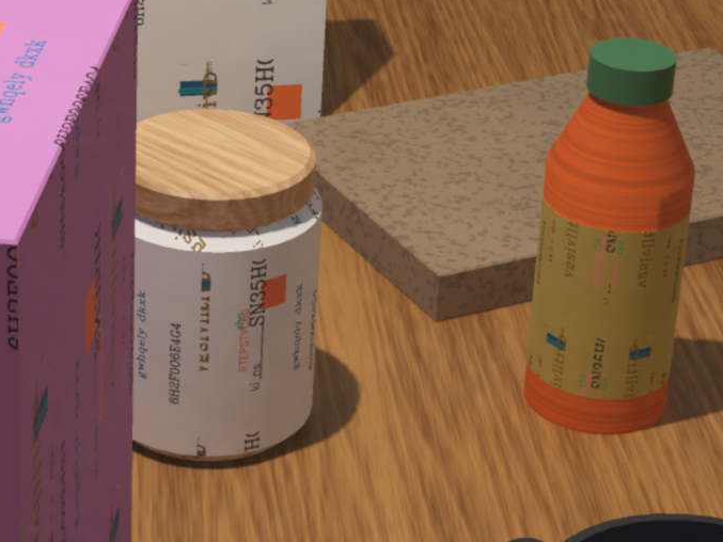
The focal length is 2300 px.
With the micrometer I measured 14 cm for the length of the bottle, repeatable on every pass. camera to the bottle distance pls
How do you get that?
Actual size ≈ 14.0 cm (your figure)
Edge pixels: (592, 433), (634, 39)
Size in the image = √((634 − 592)² + (433 − 39)²) = 396 px
Depth = focal length × actual size / size in the image = 2300 × 14.0 / 396 = 81.3 cm
